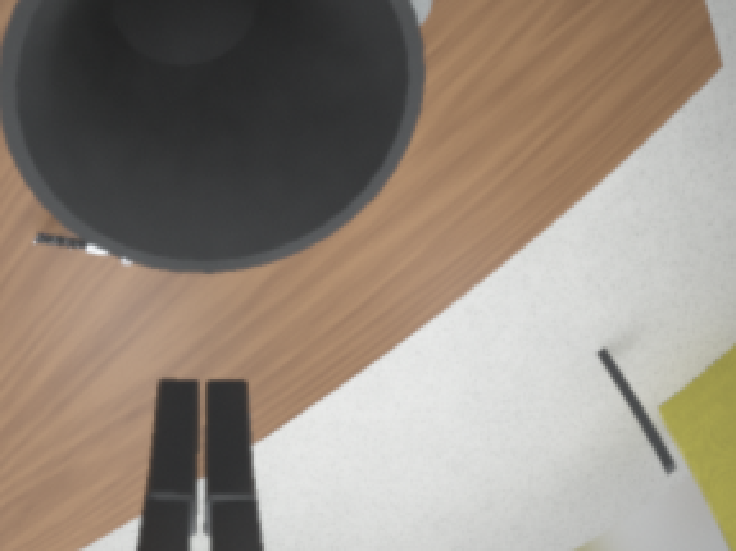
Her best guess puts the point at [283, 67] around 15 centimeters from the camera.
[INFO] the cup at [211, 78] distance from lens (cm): 14
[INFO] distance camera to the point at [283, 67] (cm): 13
